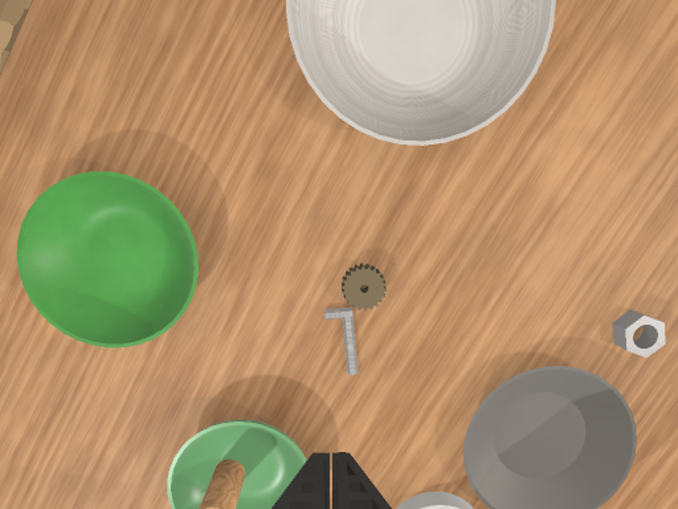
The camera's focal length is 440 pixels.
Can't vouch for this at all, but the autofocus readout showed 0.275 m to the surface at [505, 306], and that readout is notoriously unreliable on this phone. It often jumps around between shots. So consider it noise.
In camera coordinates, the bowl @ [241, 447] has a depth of 0.379 m.
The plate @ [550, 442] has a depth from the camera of 0.384 m.
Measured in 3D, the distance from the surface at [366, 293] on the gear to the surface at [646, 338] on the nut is 0.242 m.
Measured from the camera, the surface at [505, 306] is 0.368 m away.
